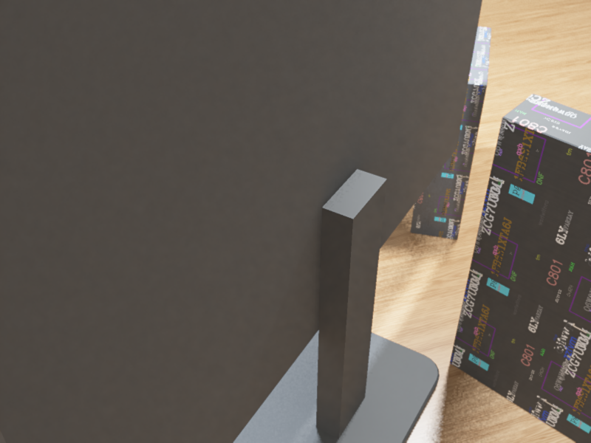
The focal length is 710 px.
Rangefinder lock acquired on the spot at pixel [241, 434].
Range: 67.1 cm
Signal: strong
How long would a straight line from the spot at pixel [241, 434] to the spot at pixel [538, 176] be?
35.9 cm
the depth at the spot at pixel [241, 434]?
67.1 cm
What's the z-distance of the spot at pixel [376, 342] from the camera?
75.8 cm
